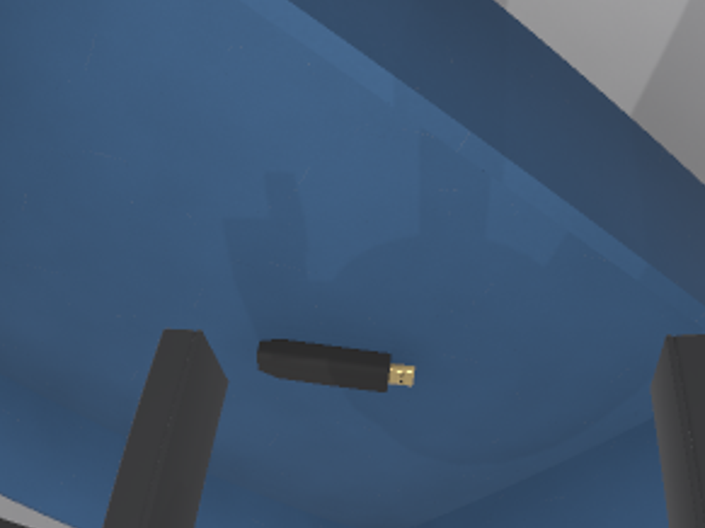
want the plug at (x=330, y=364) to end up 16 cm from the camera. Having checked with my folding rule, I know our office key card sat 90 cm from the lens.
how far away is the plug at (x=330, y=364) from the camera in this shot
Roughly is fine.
~20 cm

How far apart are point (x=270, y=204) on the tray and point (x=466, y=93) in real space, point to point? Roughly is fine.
~8 cm

